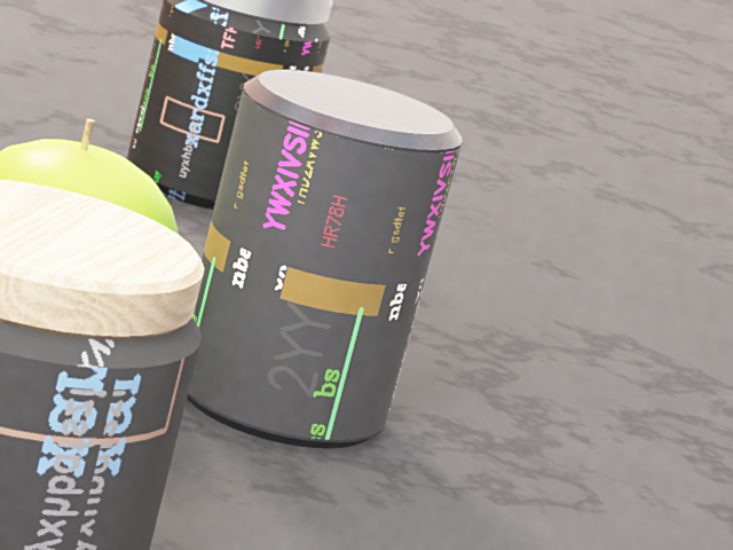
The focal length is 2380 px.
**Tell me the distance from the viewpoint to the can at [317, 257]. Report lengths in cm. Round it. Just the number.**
76

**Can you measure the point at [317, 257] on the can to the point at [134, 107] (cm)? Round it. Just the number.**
44

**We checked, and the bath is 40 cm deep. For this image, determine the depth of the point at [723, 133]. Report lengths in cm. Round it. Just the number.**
150

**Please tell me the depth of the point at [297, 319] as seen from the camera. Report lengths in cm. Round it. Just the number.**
76

